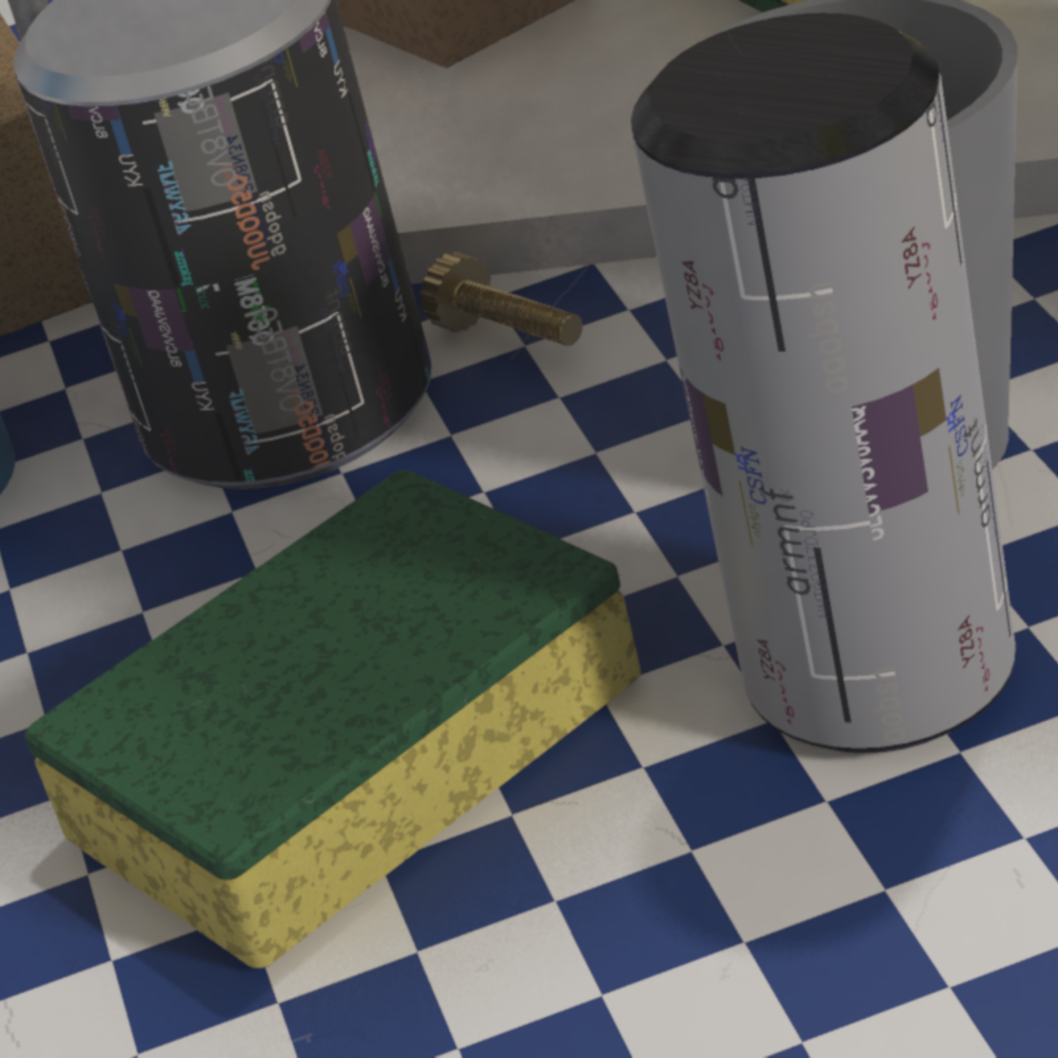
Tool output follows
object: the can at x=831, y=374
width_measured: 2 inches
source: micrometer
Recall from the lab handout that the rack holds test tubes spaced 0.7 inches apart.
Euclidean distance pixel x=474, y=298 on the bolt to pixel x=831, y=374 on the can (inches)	8.3
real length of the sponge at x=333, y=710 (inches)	4.2
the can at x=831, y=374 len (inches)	5.3
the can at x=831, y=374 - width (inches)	2
